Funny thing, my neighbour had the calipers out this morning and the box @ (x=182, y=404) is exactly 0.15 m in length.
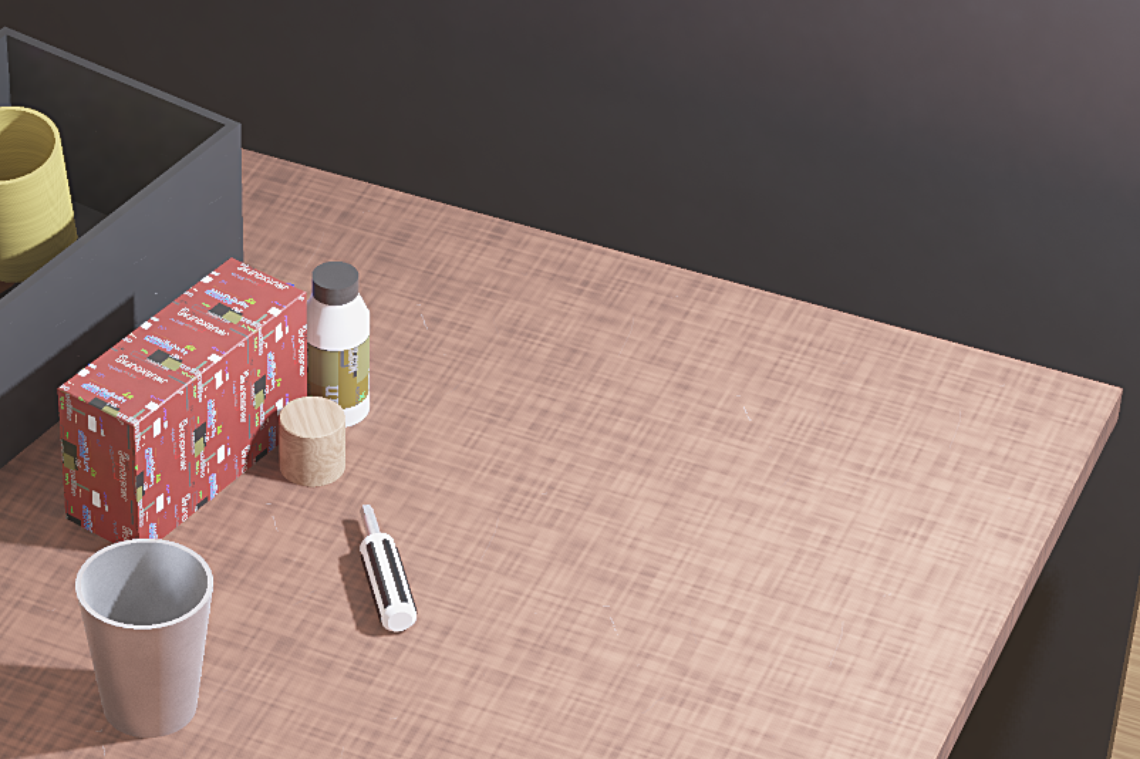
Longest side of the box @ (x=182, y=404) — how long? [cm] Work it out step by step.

Actual size ~ 15.0 cm (your figure)
So the length is 15.0 cm.
